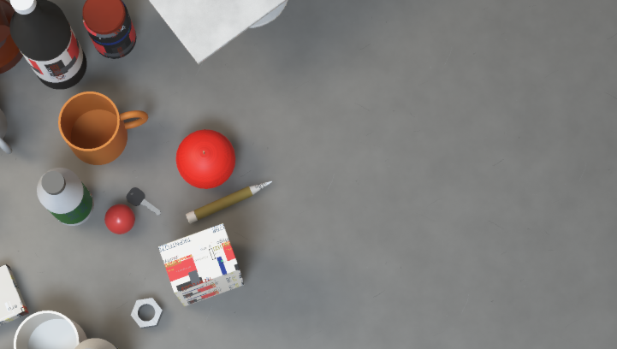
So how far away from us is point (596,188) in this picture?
Roughly 2.02 m.
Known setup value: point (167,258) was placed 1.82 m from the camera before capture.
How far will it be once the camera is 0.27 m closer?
It works out to 1.55 m.
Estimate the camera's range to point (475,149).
2.03 m from the camera.
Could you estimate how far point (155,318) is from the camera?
Depth: 1.96 m.
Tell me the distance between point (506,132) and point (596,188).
I get 0.15 m.
